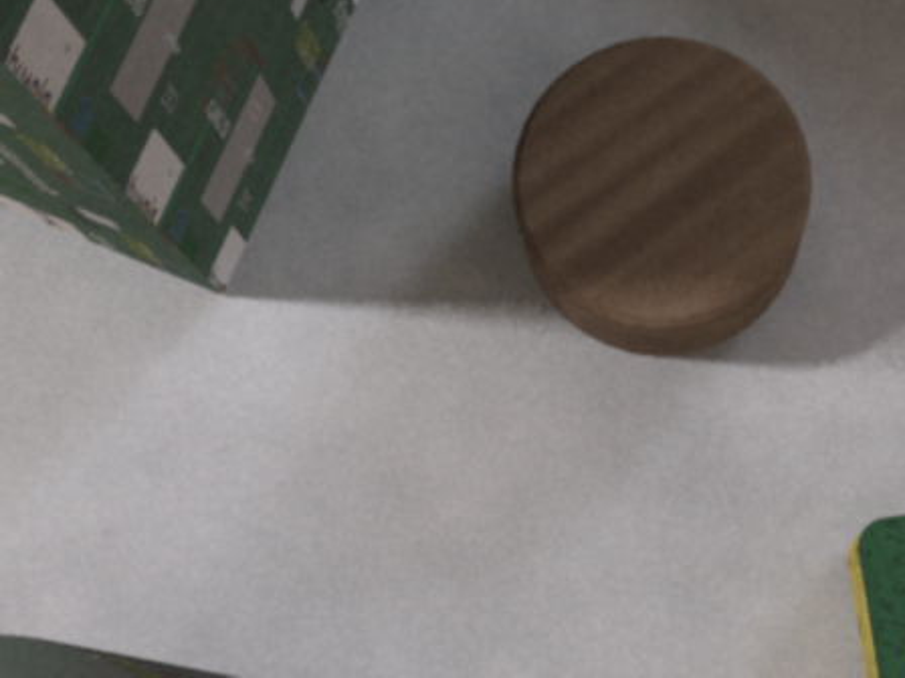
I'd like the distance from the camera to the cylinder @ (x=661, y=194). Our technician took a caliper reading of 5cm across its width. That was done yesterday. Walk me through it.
Actual size = 5.0 cm (given)
Endpoints: (520, 227), (808, 163)
Apparent size = sqrt((808 - 520)^2 + (227 - 163)^2) = 295 px
Focal length ≈ 2360 px
Distance from the camera = focal length * actual size / apparent size = 2360 * 5.0 / 295 = 40.0 cm
